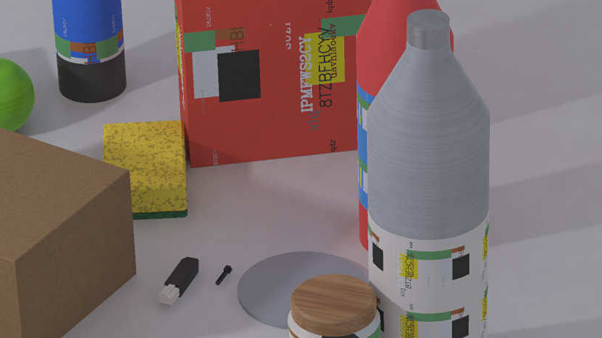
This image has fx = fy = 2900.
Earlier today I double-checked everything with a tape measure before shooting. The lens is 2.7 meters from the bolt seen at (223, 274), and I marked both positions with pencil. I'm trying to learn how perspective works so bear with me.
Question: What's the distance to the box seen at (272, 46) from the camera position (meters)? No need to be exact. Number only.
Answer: 2.8

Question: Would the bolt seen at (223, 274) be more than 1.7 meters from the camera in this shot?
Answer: Yes.

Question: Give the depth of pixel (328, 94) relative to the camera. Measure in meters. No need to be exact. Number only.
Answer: 2.8

